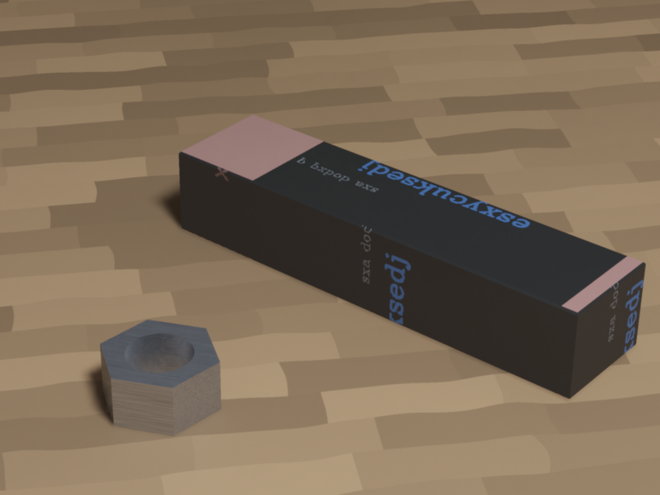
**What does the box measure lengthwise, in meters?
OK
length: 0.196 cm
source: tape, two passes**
About 0.196 metres, going by the photo. Is 0.196 cm a typo?

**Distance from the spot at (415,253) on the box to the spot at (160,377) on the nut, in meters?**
Around 0.109 metres

